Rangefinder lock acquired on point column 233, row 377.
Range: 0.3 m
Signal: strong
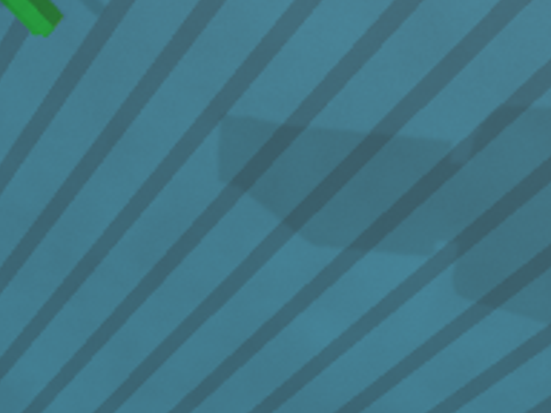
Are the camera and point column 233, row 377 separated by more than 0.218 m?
yes
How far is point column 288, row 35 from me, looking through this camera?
The camera is 0.242 m from point column 288, row 35.
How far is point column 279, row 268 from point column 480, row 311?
I get 0.051 m.
